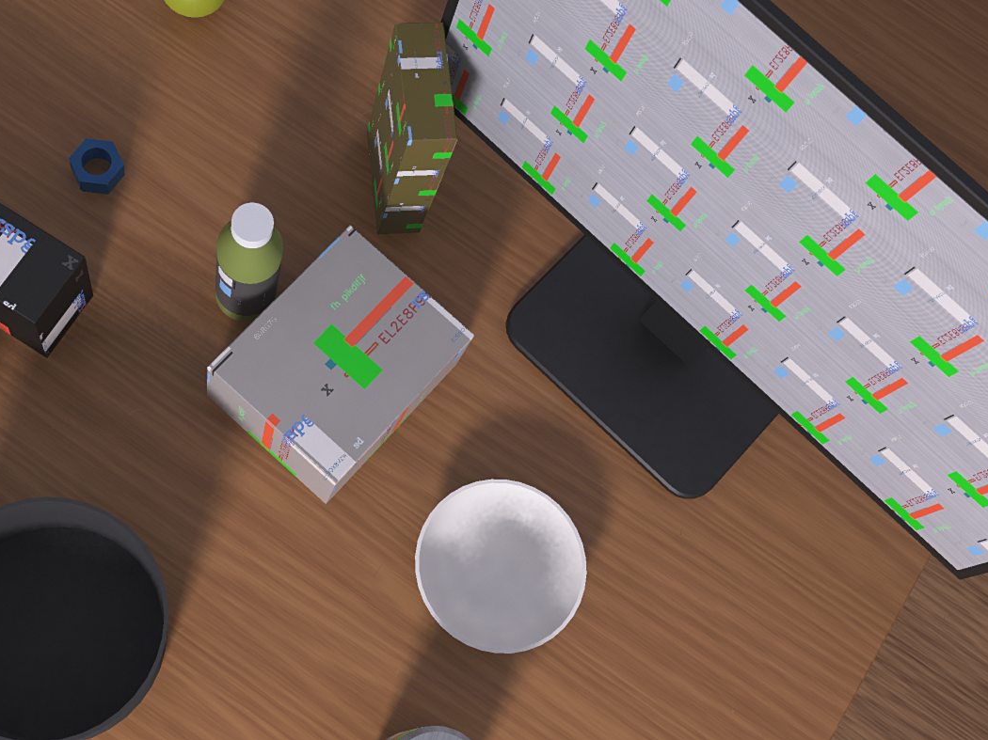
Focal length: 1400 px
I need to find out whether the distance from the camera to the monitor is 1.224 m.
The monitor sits 0.954 m from the camera.
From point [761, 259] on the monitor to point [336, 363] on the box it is 0.316 m.
